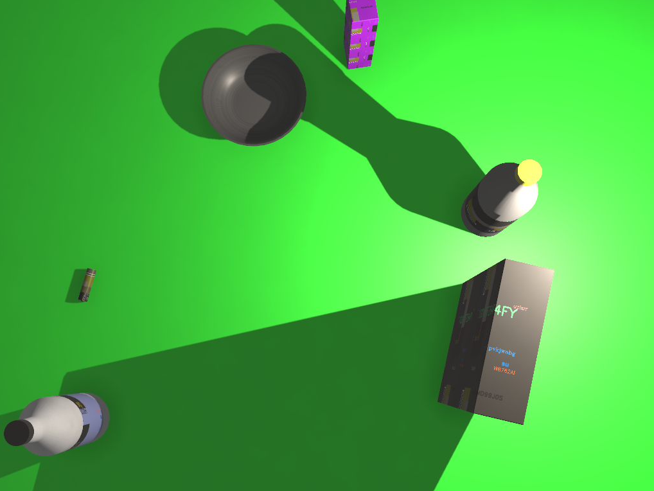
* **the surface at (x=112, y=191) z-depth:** 139 centimetres
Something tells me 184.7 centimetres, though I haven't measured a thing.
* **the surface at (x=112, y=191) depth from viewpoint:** 139 centimetres
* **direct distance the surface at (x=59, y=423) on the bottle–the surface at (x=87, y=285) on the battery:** 28.1 centimetres
